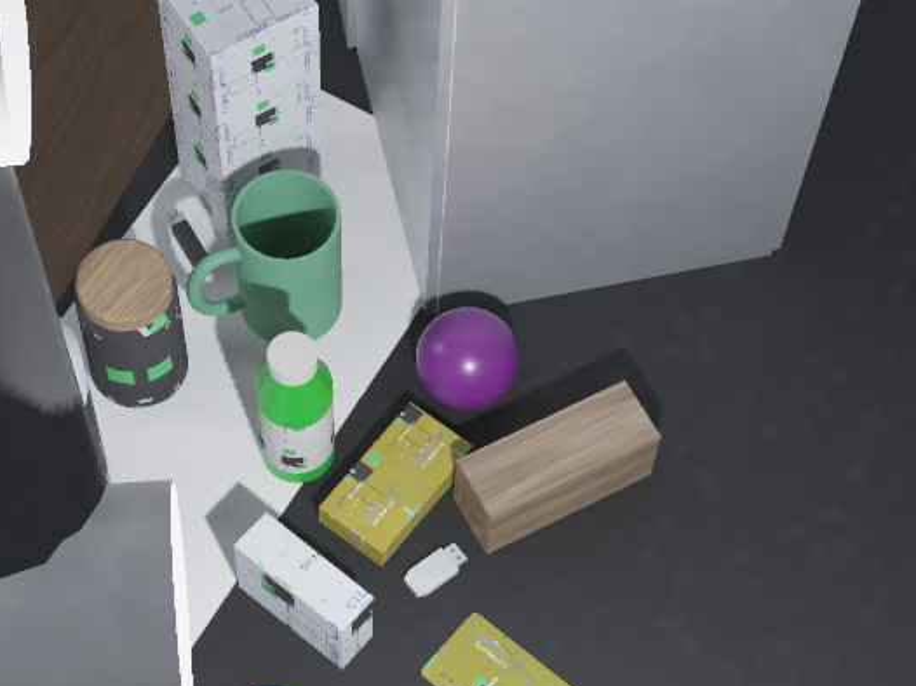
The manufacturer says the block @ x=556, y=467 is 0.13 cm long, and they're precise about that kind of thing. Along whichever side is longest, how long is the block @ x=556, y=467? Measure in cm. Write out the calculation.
0.13 cm can't be right, so I'll go by the picture.
Depth ≈ 141.7 cm
Endpoints: (462, 511), (650, 420)
Apparent size = √((650 - 462)² + (511 - 420)²) = 209 px
Focal length ≈ 2260 px
True size = depth · apparent size / focal length = 141.7 · 209 / 2260 = 13.1 cm
